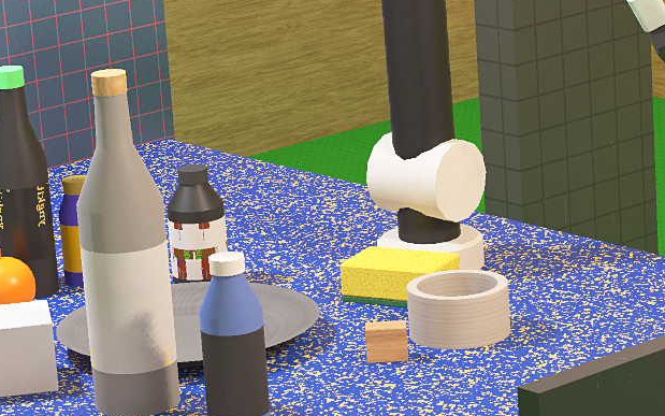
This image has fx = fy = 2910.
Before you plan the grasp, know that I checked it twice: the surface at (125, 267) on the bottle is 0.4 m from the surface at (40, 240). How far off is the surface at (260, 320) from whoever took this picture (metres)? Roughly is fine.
approximately 2.4 m

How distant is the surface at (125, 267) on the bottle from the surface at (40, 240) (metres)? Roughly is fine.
0.4 m

